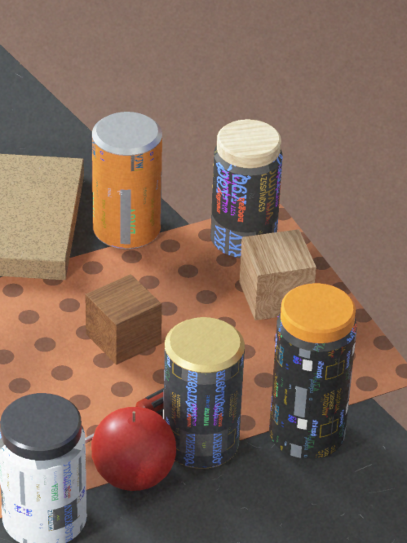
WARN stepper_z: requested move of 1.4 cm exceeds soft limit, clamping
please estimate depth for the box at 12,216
183 cm
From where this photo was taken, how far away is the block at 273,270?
173 cm
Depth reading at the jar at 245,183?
176 cm
